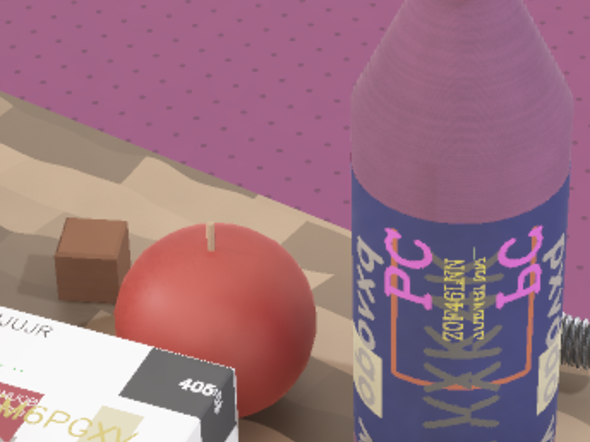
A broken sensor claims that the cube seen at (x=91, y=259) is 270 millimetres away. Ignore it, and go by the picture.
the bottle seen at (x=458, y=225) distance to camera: 703 millimetres
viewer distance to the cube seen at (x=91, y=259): 852 millimetres
